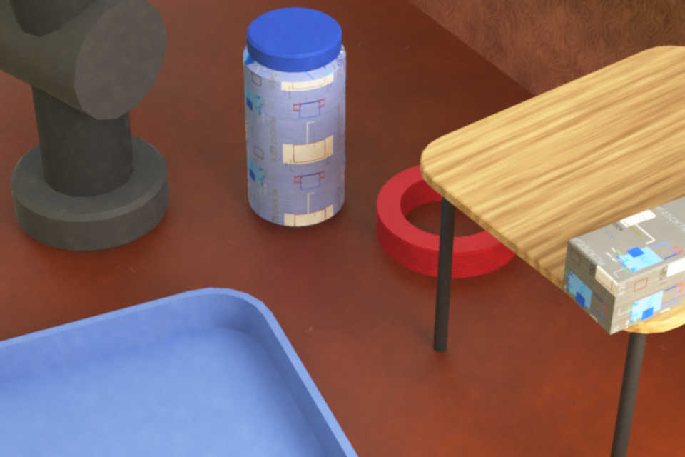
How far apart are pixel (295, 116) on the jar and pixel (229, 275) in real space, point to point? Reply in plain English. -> Roughly 12.6 centimetres.
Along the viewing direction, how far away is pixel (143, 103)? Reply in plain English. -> It's 132 centimetres away.
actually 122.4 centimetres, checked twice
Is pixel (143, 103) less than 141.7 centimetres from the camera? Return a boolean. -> true
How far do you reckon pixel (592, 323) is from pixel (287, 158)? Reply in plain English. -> I get 23 centimetres.
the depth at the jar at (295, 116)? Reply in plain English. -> The camera is 103.8 centimetres from the jar at (295, 116).
